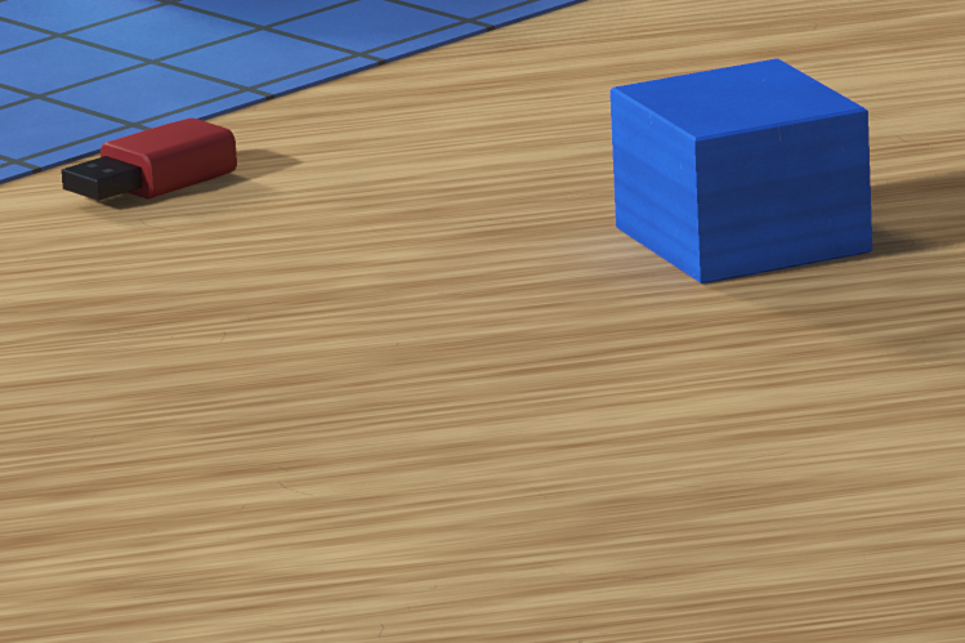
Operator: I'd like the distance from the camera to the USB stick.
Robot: About 1.37 m.
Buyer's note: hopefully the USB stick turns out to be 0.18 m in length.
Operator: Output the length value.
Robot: About 0.04 m.
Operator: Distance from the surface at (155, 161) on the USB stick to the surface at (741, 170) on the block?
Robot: About 0.14 m.
